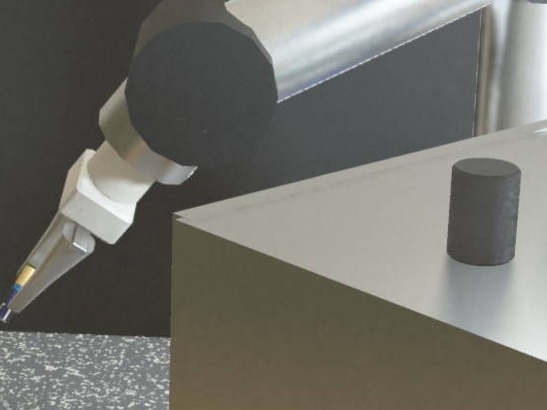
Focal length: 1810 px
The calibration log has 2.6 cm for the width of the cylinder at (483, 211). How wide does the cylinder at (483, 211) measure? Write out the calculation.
Actual size ≈ 2.6 cm (given)
No estimate is needed, so the answer is 2.6 cm.
